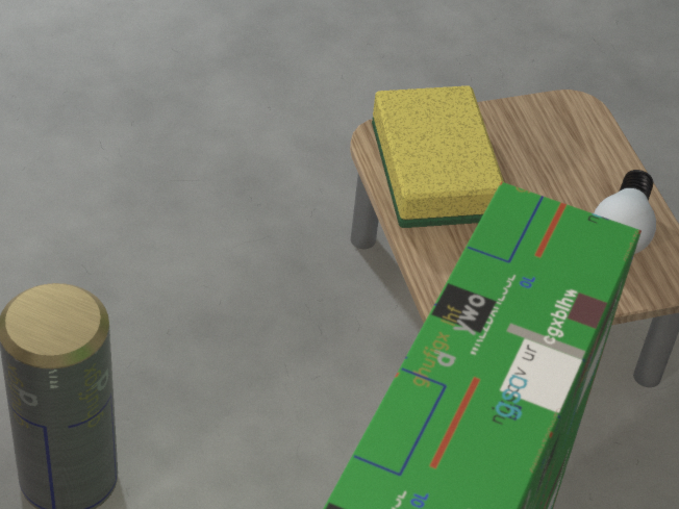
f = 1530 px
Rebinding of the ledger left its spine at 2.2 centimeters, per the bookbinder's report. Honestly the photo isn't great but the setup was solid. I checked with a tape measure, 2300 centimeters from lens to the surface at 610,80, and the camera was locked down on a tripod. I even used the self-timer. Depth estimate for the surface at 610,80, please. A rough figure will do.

2300 centimeters can't be right. It looks like about 109 centimeters.

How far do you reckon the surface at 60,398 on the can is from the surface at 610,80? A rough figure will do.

about 52 centimeters

